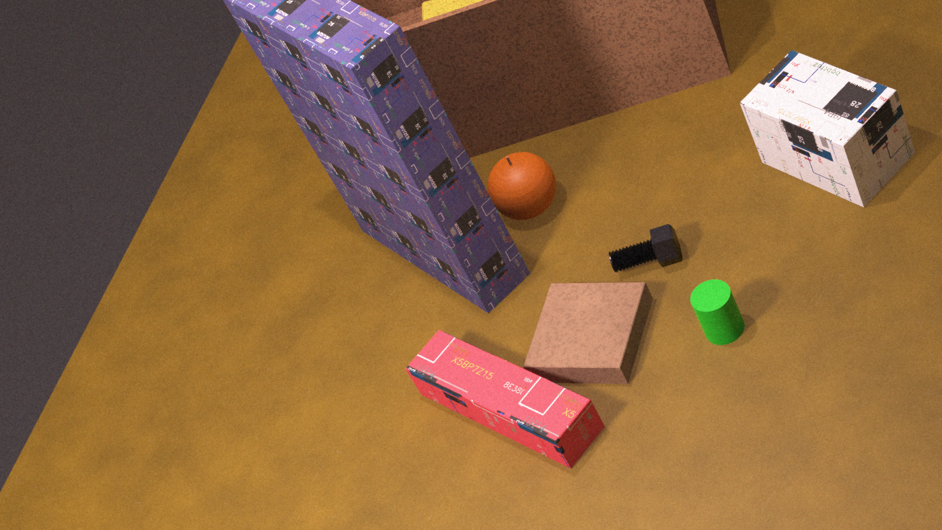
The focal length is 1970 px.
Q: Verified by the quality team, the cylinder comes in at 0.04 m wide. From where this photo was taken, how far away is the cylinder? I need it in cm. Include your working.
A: Physical span ≈ 4.0 cm (from the question)
Endpoints: (698, 320), (736, 304)
Span in the image = √((736 − 698)² + (320 − 304)²) = 41 px
Depth = focal length × physical span / span in the image = 1970 × 4.0 / 41 = 192.2 cm
